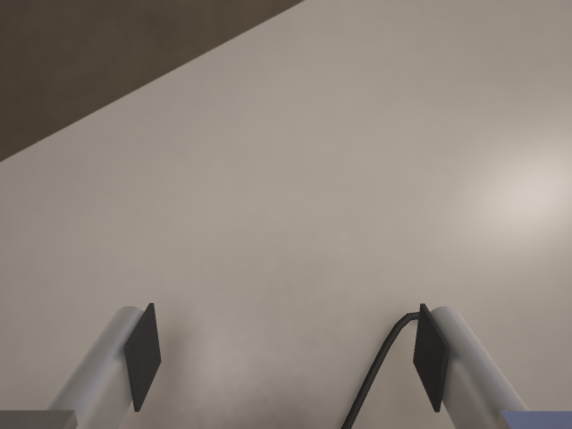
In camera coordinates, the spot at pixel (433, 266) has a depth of 185 millimeters.
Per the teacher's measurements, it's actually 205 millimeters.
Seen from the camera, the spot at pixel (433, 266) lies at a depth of 205 millimeters.
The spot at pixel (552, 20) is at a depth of 280 millimeters.
